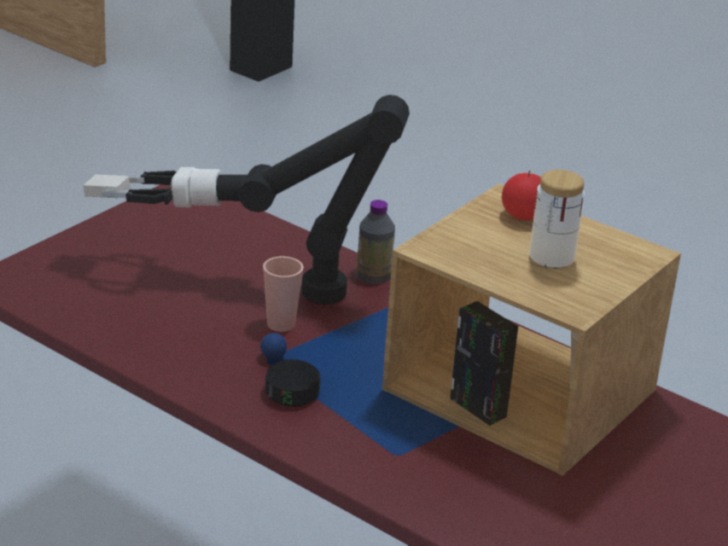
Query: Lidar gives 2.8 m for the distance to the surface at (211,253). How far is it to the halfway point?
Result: 1.4 m
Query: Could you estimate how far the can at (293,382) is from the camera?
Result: 2.41 m
